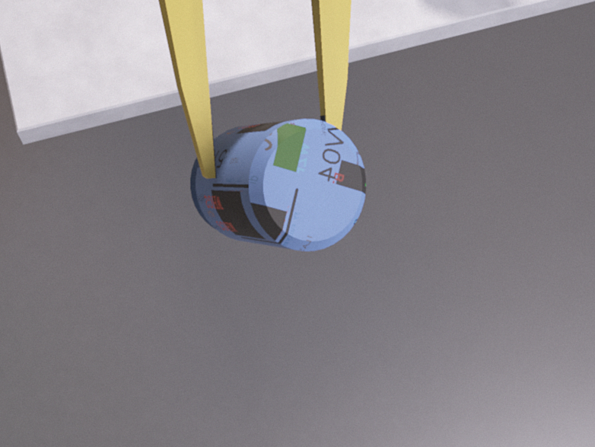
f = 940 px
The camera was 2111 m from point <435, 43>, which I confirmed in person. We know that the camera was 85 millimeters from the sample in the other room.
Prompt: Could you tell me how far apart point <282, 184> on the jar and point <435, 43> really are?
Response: Approx. 1677 millimeters

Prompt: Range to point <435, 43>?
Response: About 2111 millimeters, going by the photo. Is 2111 m a typo?

